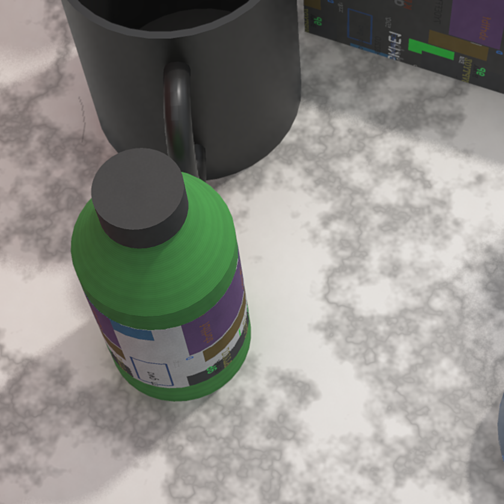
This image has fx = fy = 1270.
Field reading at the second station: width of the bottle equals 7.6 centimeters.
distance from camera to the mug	62.9 centimeters
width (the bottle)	7.6 centimeters
